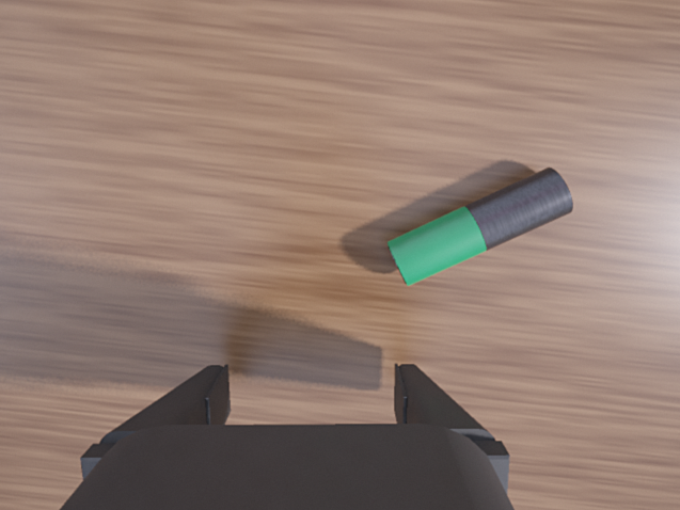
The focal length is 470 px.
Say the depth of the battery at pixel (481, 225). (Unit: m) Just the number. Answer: 0.126
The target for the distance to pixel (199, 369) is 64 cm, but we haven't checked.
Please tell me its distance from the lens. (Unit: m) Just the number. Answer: 0.154
